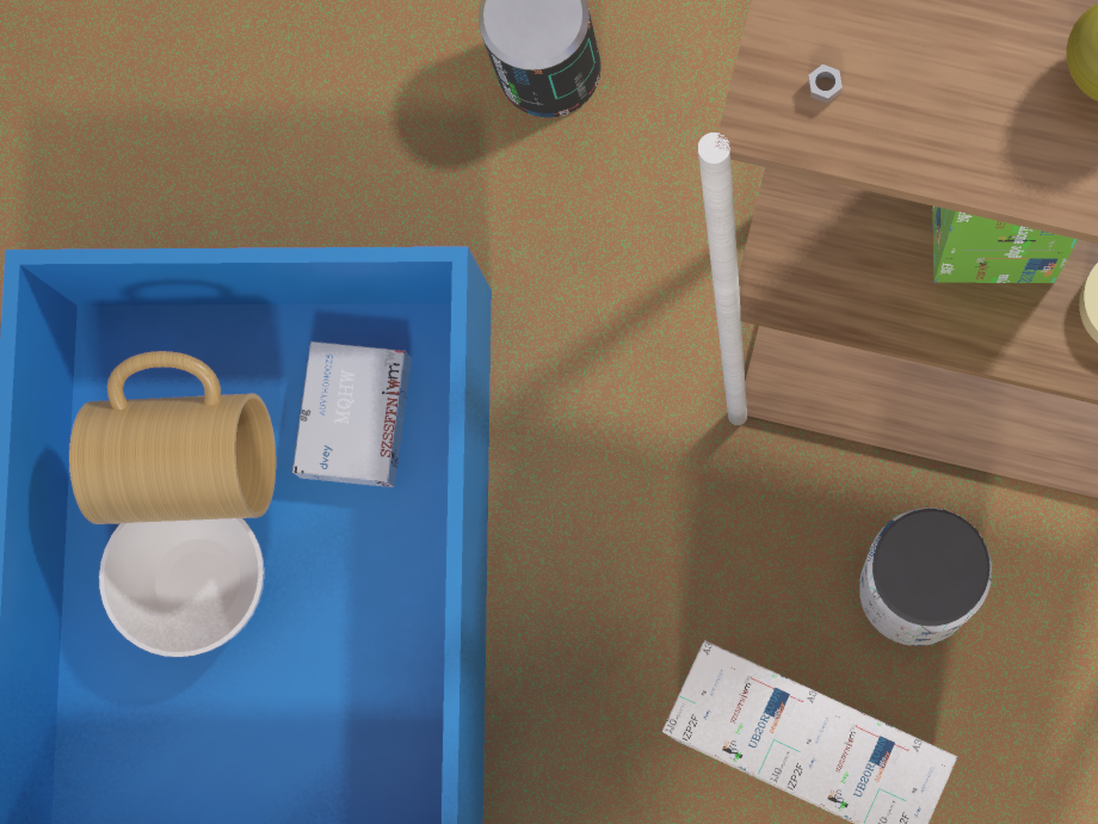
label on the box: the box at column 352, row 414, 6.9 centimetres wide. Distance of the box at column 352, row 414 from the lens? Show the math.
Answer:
Physical size ≈ 6.9 cm (given)
Endpoints: (302, 407), (402, 420)
Apparent size = √((402 − 302)² + (420 − 407)²) = 101 px
Focal length ≈ 2140 px
Distance from the camera = focal length × physical size ÷ apparent size = 2140 × 6.9 ÷ 101 = 146.2 cm
